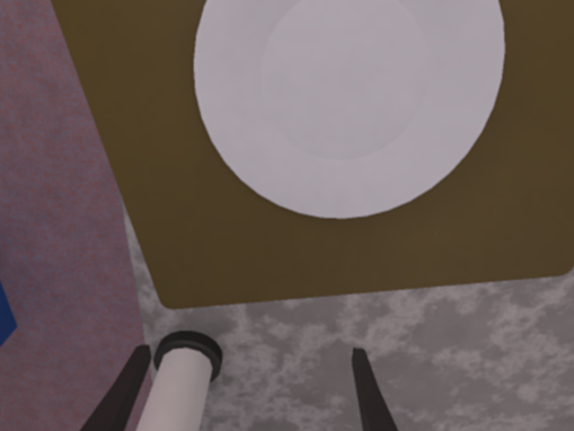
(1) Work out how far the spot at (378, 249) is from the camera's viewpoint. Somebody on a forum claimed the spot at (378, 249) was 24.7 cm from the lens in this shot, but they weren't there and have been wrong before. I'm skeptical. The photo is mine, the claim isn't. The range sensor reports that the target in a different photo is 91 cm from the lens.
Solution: 46 cm
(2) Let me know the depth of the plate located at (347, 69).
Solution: 36 cm
